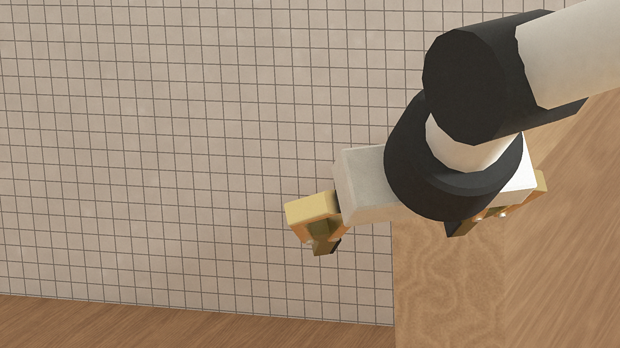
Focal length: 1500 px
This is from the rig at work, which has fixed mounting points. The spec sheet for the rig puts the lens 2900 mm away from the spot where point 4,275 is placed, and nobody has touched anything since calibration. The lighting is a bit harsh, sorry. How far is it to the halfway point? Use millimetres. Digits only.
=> 1450
